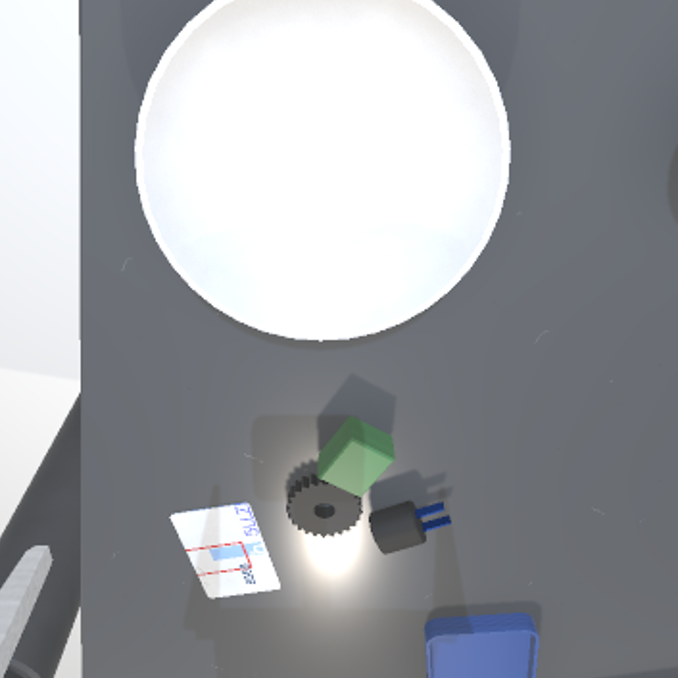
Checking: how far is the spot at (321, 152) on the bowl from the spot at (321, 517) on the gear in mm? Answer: 227 millimeters.
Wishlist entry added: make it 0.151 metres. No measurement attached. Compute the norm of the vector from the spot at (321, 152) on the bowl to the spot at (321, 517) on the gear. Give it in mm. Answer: 227 millimeters.
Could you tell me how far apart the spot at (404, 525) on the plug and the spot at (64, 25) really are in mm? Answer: 1079 millimeters.
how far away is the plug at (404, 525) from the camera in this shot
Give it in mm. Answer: 394 millimeters.
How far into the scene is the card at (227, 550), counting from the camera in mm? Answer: 432 millimeters.
